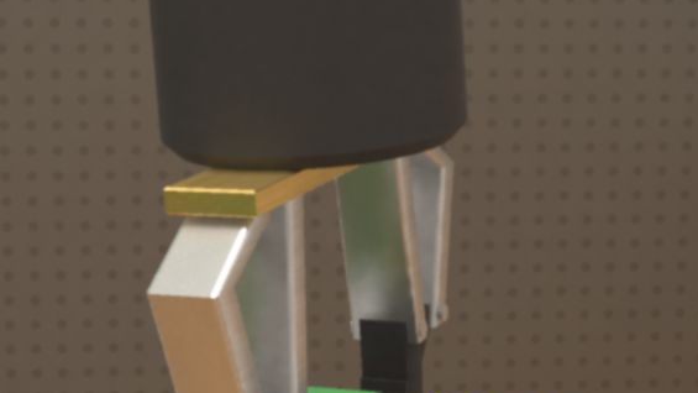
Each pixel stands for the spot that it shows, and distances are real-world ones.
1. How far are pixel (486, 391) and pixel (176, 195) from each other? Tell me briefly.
The straight-line distance between pixel (486, 391) and pixel (176, 195) is 276.4 cm.
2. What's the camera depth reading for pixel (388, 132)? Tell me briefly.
The depth at pixel (388, 132) is 38.2 cm.
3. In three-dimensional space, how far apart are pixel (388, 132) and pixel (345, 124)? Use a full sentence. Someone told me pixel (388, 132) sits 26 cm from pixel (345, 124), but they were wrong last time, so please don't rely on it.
Measured point to point, pixel (388, 132) and pixel (345, 124) are 1.1 cm apart.
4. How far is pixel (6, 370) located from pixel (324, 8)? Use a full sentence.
Measured point to point, pixel (6, 370) and pixel (324, 8) are 274.8 cm apart.
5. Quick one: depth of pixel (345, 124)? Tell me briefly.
The range from the camera to pixel (345, 124) is 37.8 cm.
